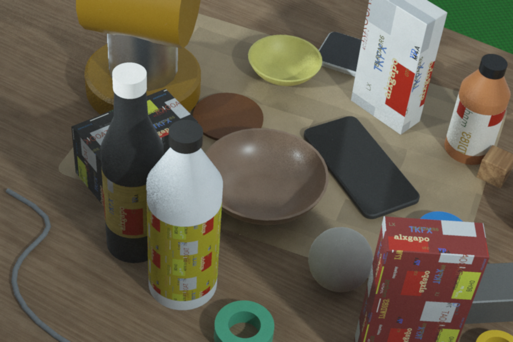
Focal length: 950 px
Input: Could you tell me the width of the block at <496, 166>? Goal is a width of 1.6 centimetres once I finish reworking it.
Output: Approximately 3.5 centimetres
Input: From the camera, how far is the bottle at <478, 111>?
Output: Approximately 109.1 centimetres
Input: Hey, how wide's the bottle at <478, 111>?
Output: Approximately 5.7 centimetres
